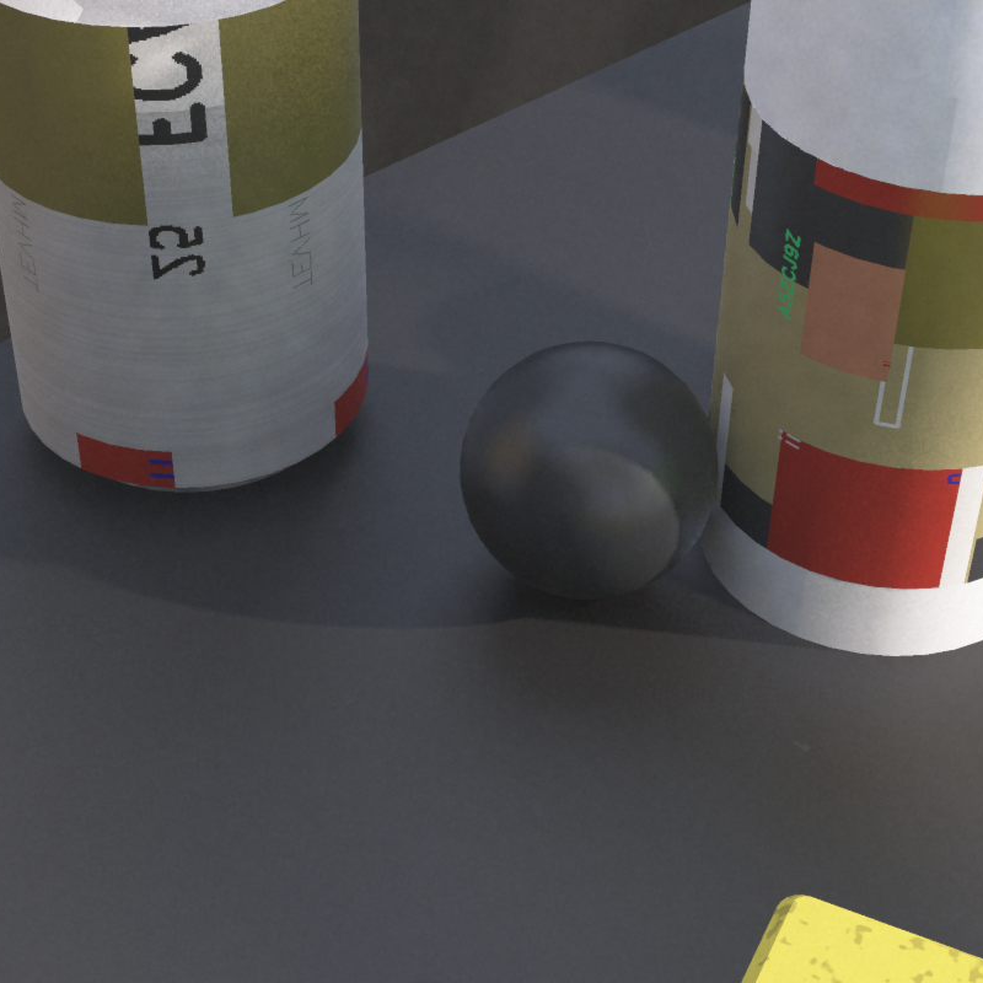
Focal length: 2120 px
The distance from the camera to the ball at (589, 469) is 33 cm.
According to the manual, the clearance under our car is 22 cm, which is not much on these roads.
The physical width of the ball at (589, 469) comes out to 4 cm.
